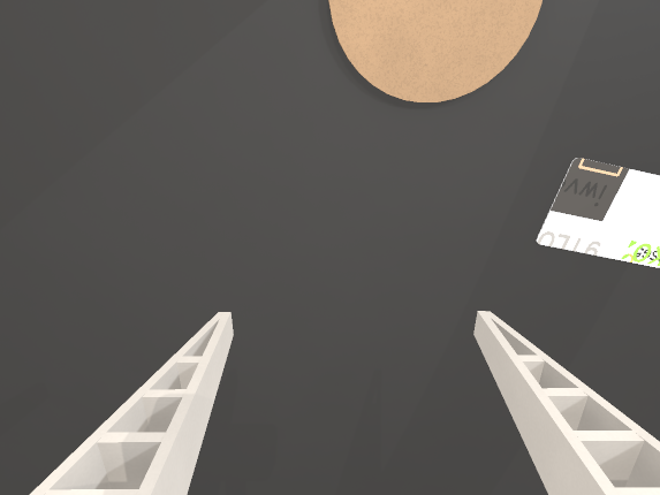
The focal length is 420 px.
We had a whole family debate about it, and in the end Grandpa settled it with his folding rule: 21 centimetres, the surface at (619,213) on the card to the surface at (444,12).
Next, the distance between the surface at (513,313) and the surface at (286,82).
27.2 centimetres
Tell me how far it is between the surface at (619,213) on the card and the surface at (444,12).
21 centimetres
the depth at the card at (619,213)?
33.7 centimetres
